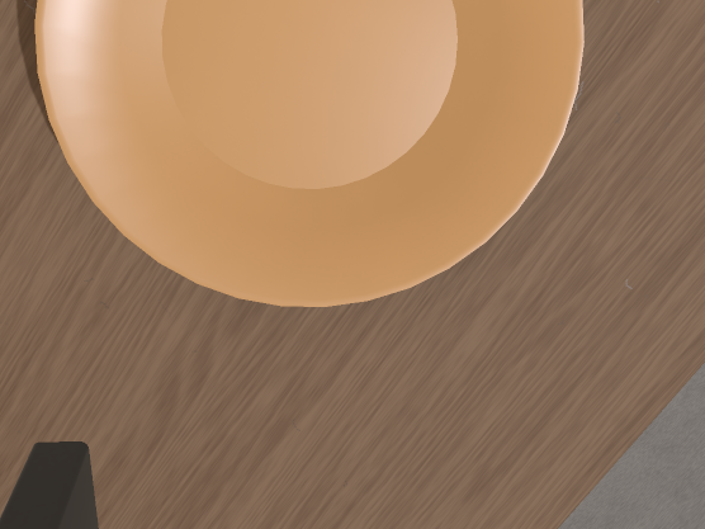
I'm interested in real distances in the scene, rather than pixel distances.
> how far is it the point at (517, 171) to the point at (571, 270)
2.3 in
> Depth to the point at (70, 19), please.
13.3 in
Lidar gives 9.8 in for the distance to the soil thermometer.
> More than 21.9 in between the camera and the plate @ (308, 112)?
No
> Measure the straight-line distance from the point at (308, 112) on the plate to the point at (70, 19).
3.5 in
